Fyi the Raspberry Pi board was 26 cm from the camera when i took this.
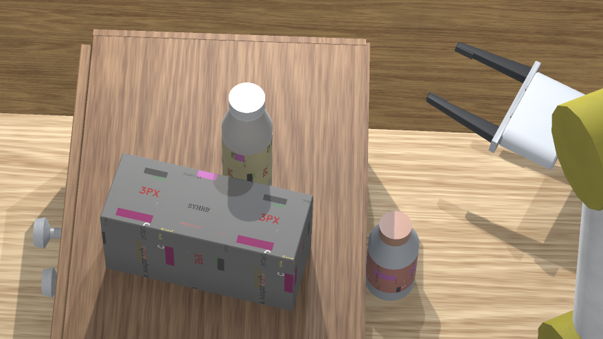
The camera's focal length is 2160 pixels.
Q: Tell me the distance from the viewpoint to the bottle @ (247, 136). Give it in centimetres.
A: 179 cm
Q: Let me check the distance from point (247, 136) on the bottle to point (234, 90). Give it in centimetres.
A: 4 cm
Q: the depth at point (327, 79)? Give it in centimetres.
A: 194 cm
